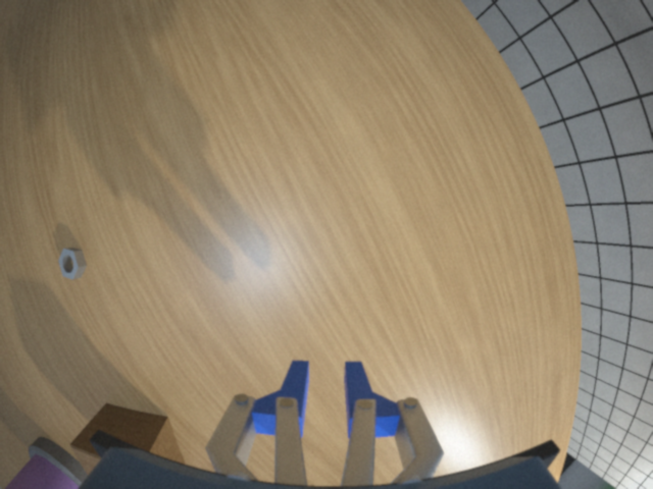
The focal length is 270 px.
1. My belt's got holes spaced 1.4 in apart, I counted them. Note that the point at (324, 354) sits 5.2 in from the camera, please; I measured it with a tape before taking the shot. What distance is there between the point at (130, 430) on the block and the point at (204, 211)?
5.3 in
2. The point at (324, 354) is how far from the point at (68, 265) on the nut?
6.2 in
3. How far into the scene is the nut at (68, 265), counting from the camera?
4 in
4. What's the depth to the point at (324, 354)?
5.2 in
